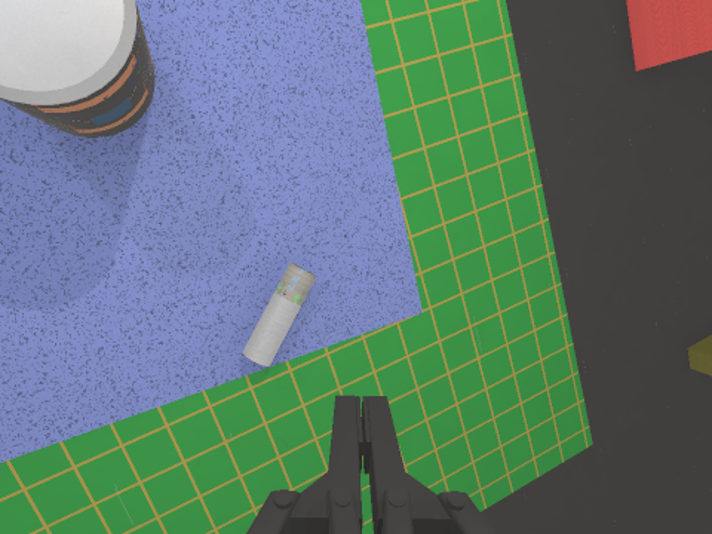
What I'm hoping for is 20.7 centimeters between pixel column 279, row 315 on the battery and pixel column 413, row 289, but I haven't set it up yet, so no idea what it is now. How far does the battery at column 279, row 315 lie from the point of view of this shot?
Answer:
About 29.6 centimeters.
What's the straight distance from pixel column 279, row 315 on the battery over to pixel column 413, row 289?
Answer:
About 11.2 centimeters.
